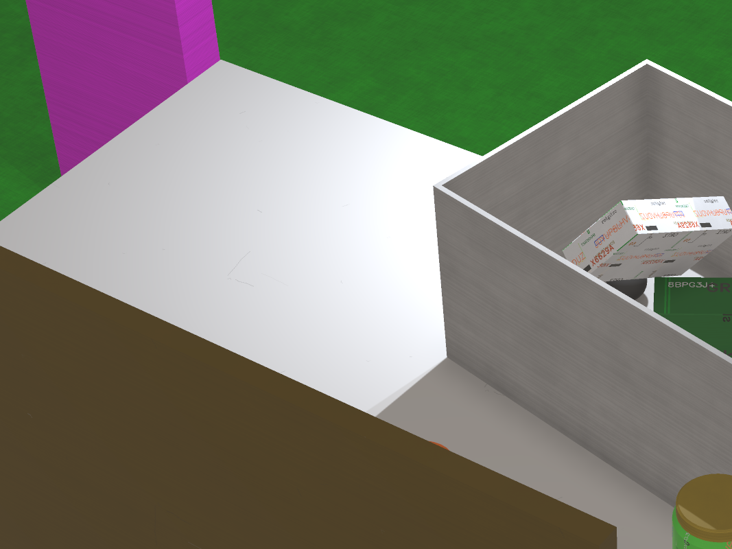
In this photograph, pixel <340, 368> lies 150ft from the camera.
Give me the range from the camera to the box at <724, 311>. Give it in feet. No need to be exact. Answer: Maybe 7ft.
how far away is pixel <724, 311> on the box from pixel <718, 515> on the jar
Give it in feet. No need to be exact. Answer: The distance is about 1ft.
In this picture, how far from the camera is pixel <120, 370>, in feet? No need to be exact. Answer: It's roughly 6ft from the lens.
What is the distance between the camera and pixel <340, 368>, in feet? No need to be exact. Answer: It looks closer to 8ft, so I'd double-check that 150ft.
